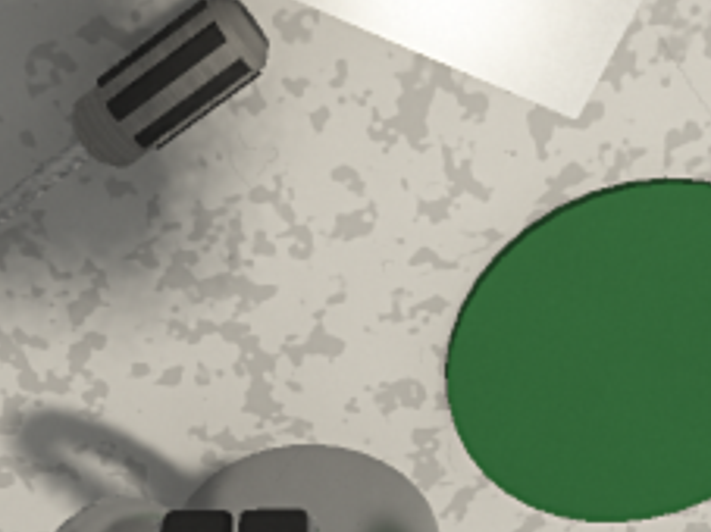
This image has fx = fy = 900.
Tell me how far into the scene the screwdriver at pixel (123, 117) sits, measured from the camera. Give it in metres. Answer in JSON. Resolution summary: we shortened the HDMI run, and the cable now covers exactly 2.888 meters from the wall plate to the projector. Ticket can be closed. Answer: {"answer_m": 0.175}
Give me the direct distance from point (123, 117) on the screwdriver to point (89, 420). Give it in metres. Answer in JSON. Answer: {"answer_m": 0.086}
